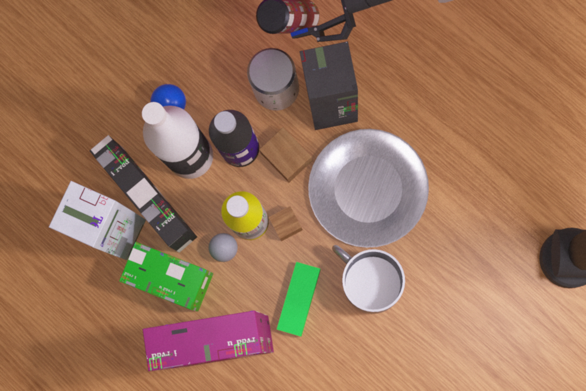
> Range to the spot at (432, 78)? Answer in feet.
5.4
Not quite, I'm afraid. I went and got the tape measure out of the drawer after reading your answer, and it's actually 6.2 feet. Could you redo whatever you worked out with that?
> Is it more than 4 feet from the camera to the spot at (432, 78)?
Yes.
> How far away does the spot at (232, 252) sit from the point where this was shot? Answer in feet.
6
